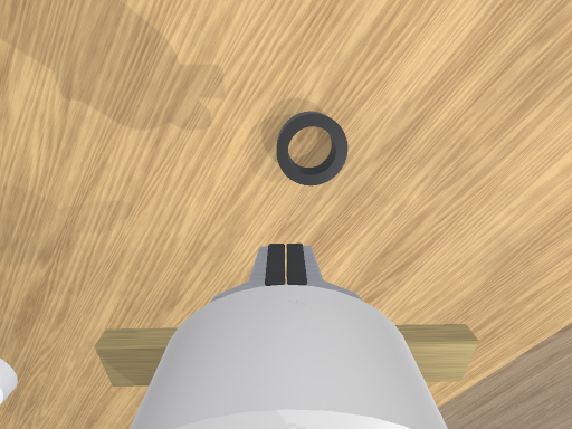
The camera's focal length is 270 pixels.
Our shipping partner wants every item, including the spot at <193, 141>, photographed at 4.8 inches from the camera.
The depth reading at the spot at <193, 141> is 7.5 inches.
